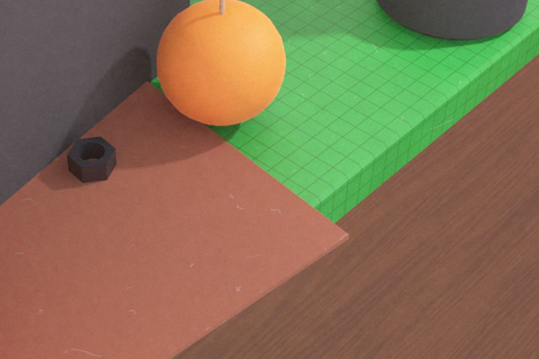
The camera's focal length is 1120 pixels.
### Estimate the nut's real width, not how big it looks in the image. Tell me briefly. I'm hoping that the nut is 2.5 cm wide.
The width of the nut is 2.2 cm.

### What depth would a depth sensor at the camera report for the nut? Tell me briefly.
Relative to the camera, the nut sits at a depth of 51.5 cm.

